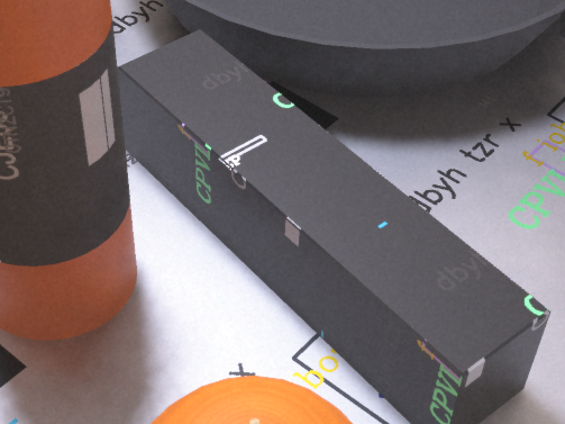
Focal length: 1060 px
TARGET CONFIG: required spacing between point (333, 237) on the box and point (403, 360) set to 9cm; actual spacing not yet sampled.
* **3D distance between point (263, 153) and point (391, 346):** 9cm
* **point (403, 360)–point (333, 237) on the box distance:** 5cm
